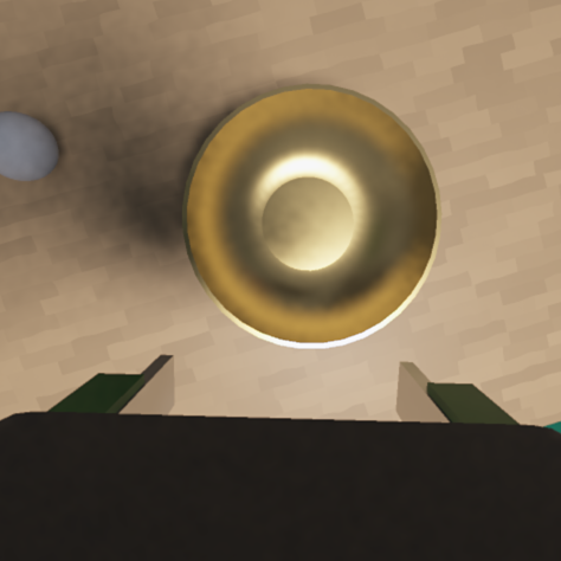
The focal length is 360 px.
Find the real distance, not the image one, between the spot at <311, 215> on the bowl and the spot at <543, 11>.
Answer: 0.231 m
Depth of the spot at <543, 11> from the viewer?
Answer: 0.26 m
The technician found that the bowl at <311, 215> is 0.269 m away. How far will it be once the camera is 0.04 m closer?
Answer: 0.229 m
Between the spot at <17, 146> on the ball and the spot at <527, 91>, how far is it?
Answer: 0.357 m
